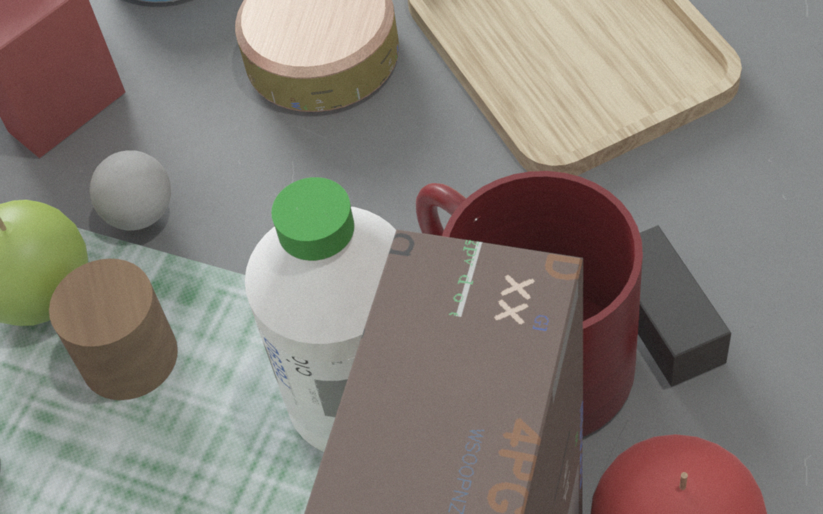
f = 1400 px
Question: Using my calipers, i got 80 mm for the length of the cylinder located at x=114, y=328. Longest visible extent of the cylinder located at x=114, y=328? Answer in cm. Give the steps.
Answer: Physical span = 8.0 cm (from the question)
So the length is 8.0 cm.
